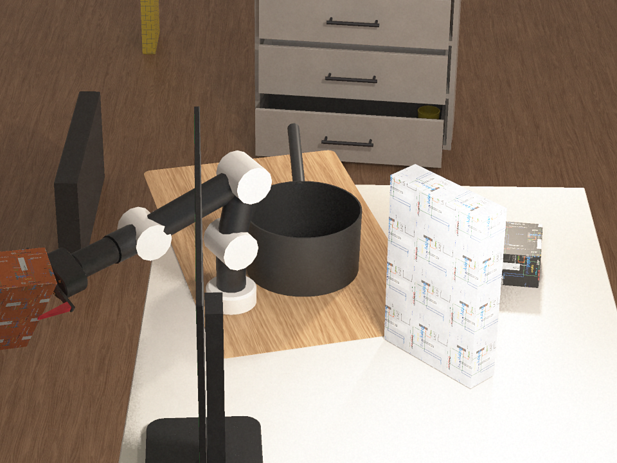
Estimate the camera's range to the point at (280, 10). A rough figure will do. The camera is separated from the point at (280, 10) by 16 feet.
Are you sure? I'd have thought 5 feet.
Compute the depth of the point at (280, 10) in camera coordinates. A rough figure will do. In camera coordinates, the point at (280, 10) has a depth of 16 feet.
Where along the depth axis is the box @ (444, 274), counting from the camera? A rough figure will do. The z-distance from the camera to the box @ (444, 274) is 9 feet.
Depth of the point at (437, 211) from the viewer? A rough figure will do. The z-distance from the camera to the point at (437, 211) is 9 feet.
